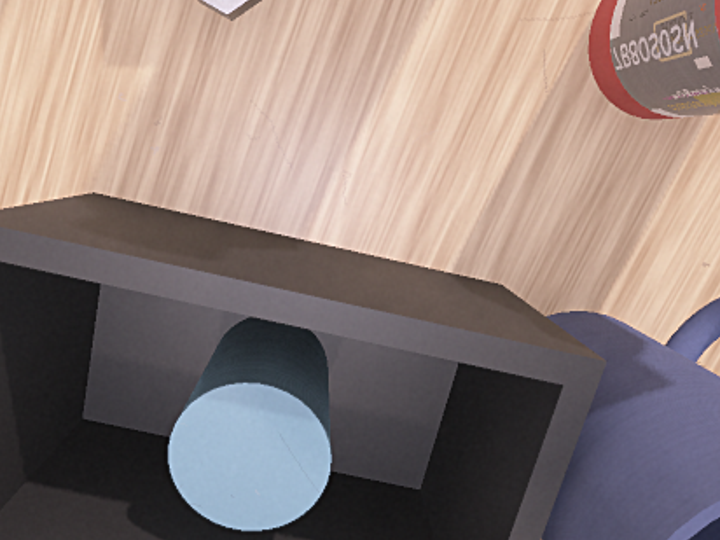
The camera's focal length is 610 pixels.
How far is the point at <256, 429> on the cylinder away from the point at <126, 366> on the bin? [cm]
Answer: 8.5
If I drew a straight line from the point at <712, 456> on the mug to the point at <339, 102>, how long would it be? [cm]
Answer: 14.1
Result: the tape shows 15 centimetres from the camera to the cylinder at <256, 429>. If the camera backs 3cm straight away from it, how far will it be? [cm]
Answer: 18
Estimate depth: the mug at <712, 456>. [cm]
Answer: 12.4
